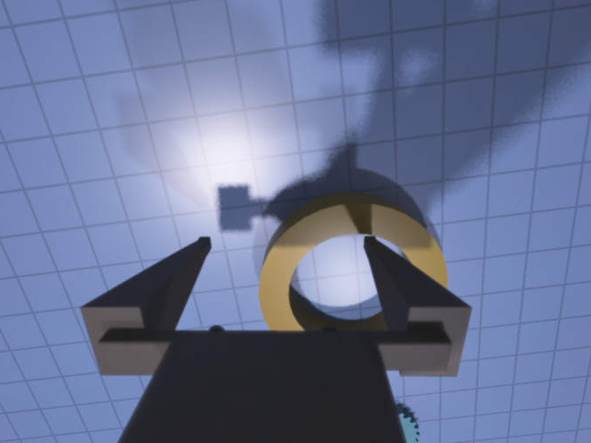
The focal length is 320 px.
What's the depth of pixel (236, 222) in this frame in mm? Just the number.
200

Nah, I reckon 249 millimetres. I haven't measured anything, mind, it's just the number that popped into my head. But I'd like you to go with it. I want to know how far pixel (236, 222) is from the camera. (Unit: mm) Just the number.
200

